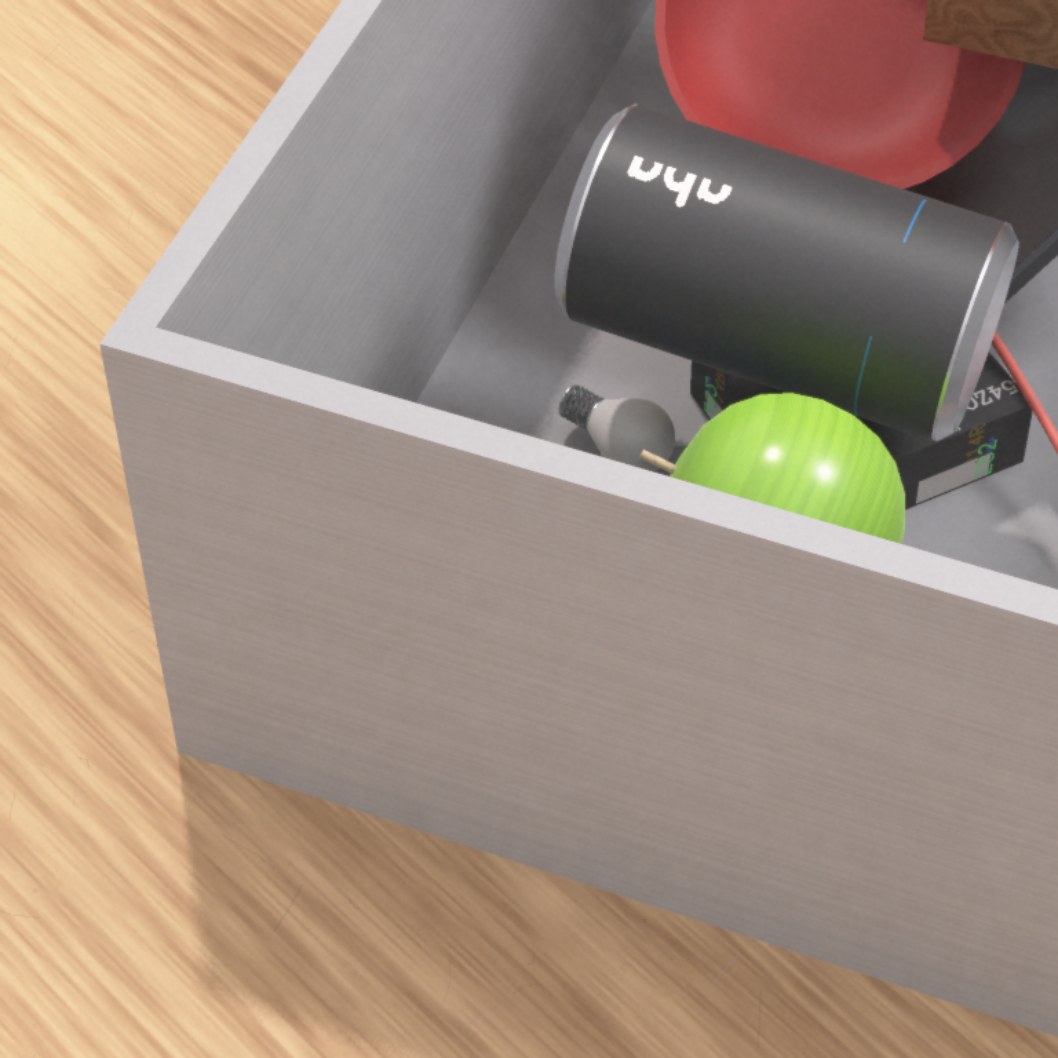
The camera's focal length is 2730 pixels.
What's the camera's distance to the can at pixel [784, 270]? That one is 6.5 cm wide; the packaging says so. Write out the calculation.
True size ≈ 6.5 cm (given)
Edges: (745, 378), (817, 161)
Size in the image = √((817 - 745)² + (378 - 161)²) = 229 px
Depth = focal length × true size / size in the image = 2730 × 6.5 / 229 = 77.5 cm
